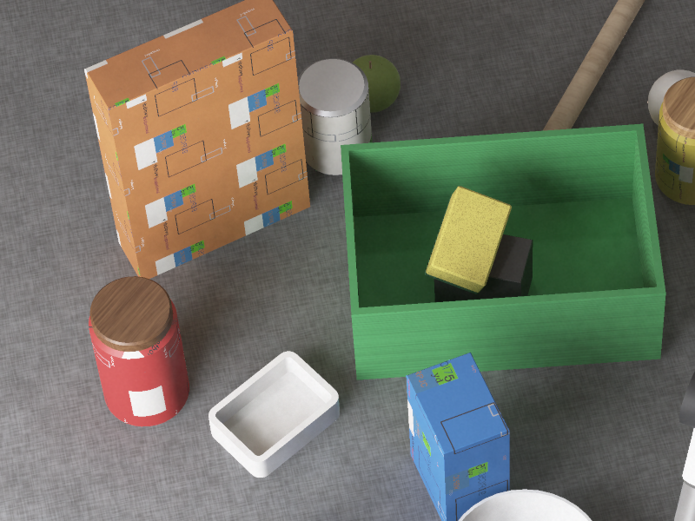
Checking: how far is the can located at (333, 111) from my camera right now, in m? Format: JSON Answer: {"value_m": 2.96}
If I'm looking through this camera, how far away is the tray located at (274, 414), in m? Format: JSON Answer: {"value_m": 2.89}
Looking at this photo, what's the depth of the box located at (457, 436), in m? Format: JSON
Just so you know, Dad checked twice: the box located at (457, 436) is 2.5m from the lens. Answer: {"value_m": 2.5}
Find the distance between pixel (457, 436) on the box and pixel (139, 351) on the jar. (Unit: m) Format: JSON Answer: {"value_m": 0.29}
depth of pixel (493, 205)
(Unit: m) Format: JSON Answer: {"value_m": 2.67}
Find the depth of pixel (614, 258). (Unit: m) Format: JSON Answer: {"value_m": 2.76}
